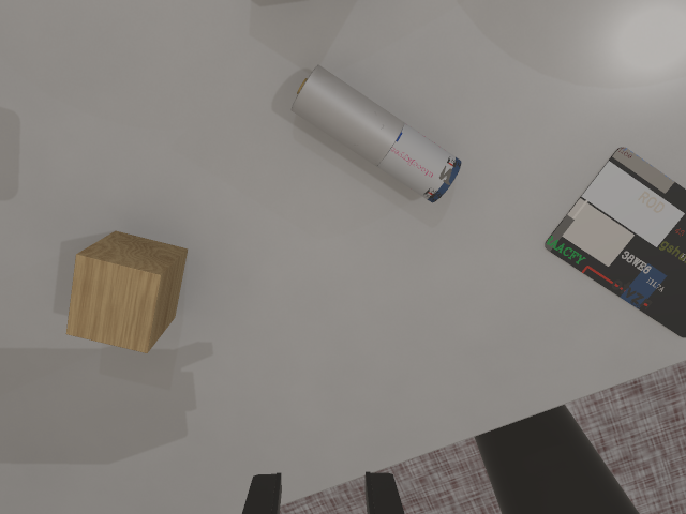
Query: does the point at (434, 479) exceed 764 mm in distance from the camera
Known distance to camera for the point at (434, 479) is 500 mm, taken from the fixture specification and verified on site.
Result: no
